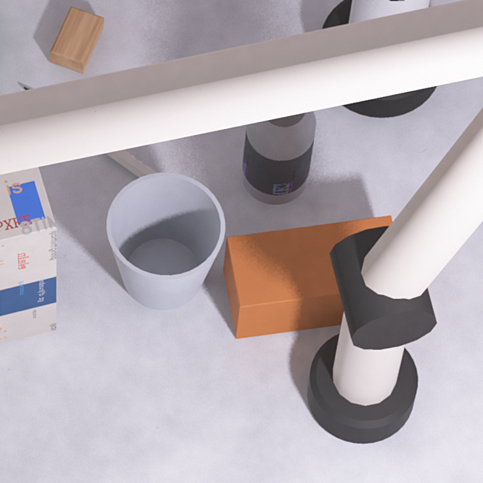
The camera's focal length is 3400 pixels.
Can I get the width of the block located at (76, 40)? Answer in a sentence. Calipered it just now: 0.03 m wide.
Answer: You said it's 0.03 m.
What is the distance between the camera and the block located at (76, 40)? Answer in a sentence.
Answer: The camera is 2.61 m from the block located at (76, 40).
